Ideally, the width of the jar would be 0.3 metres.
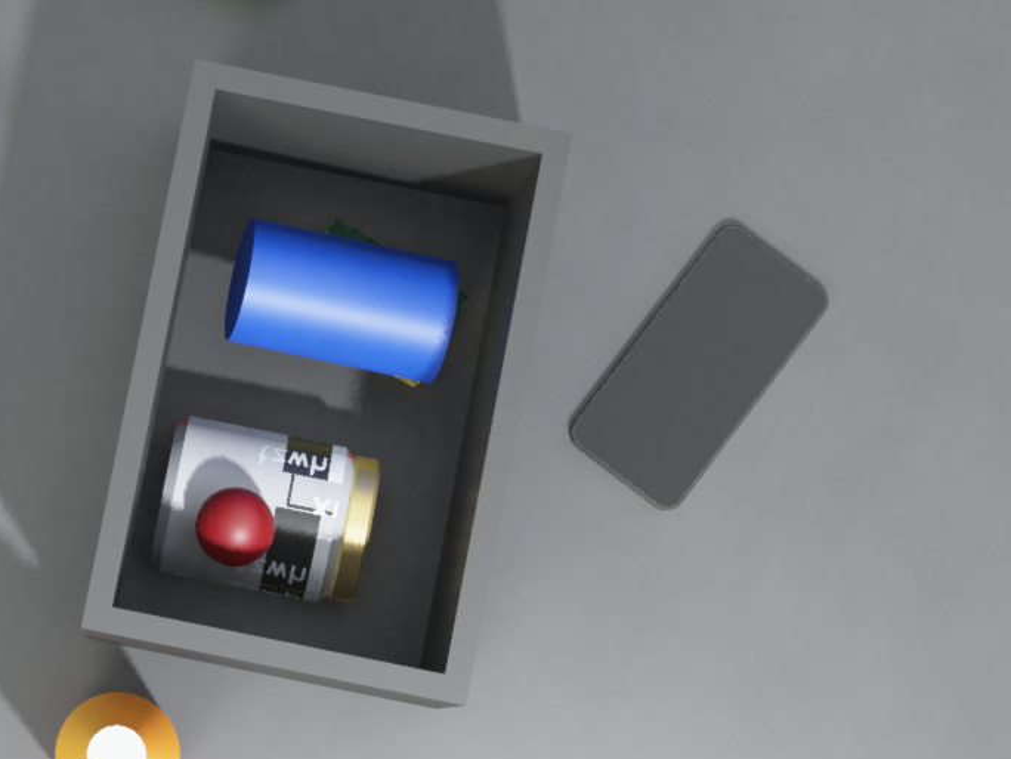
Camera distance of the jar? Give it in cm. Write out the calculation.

Physical span ≈ 11.4 cm
Edges: (164, 491), (369, 532)
Apparent span = √((369 − 164)² + (532 − 491)²) = 209 px
Focal length ≈ 4040 px
Depth = focal length × physical span ÷ apparent span = 4040 × 11.4 ÷ 209 = 220.4 cm
